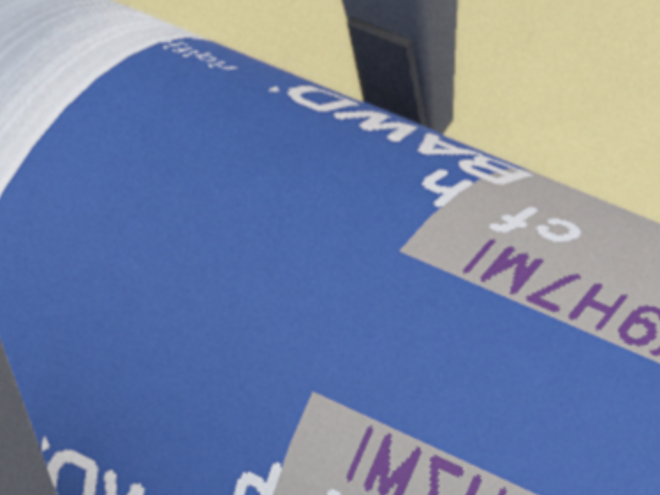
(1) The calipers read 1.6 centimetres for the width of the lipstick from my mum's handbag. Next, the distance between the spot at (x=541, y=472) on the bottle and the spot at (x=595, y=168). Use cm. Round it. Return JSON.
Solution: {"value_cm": 17}
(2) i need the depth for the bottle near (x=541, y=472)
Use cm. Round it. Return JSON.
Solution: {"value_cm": 26}
